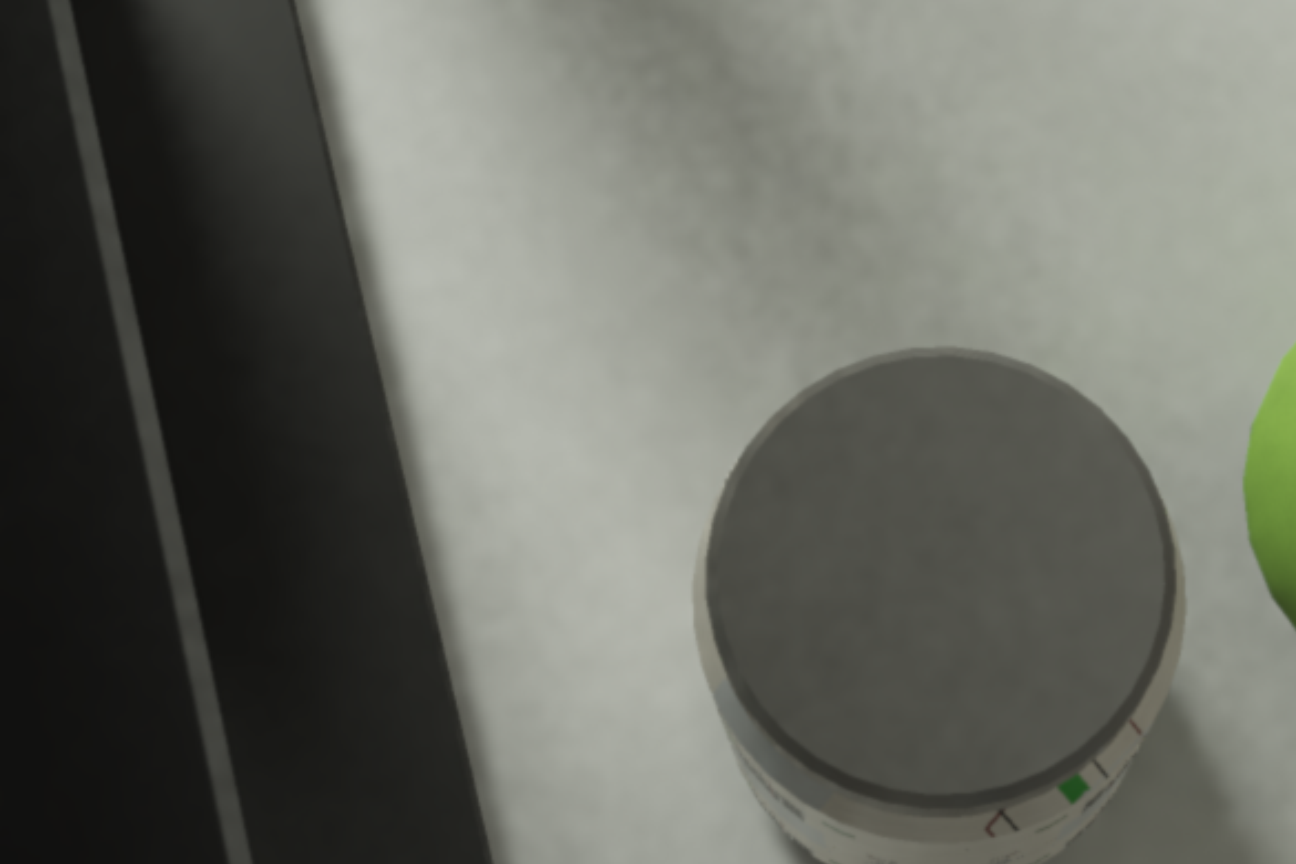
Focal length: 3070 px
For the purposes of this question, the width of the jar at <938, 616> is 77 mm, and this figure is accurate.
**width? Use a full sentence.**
The physical width of the jar at <938, 616> comes out to 77 mm.

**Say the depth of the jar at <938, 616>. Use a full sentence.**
The z-distance from the camera to the jar at <938, 616> is 467 mm.

